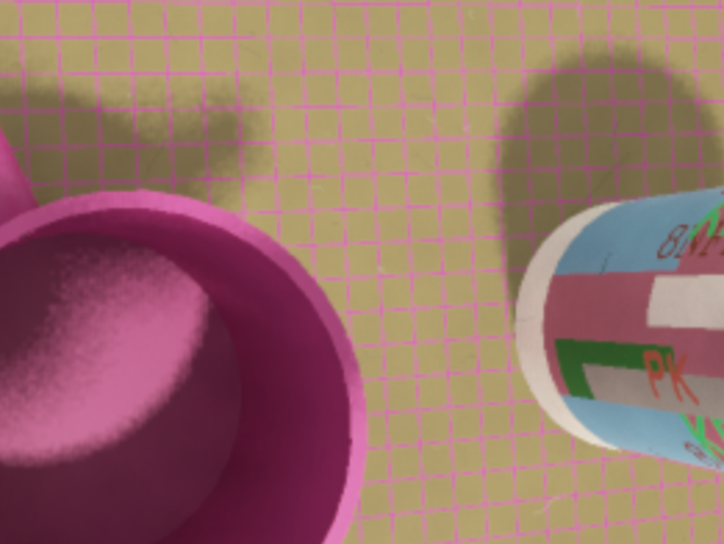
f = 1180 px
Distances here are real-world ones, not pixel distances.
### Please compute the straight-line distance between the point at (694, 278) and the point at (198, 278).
Approx. 11 cm

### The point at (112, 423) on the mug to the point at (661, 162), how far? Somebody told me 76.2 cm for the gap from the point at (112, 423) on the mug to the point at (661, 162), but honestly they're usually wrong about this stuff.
Approx. 16.5 cm

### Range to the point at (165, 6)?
Approx. 28.5 cm

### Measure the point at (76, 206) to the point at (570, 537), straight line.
Approx. 18.1 cm

